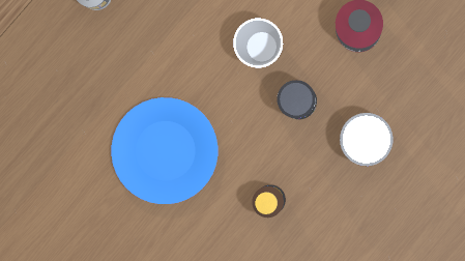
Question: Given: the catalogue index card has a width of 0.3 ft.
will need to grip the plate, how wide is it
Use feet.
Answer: 0.5

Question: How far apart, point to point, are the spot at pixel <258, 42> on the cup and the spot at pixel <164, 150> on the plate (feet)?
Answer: 0.7

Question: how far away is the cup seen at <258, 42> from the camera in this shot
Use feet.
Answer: 7.9

